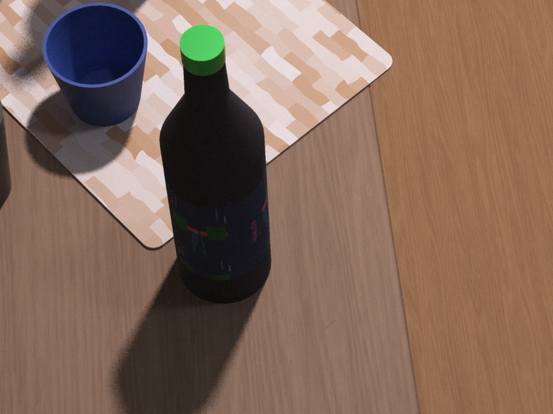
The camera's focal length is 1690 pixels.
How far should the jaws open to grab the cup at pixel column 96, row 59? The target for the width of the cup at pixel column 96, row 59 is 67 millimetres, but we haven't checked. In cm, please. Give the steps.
Depth ~ 139.4 cm
Edges: (59, 86), (147, 36)
Size in pixels = sqrt((147 - 59)**2 + (86 - 36)**2) = 101 px
True size = depth * size in pixels / focal length = 139.4 * 101 / 1690 = 8.3 cm
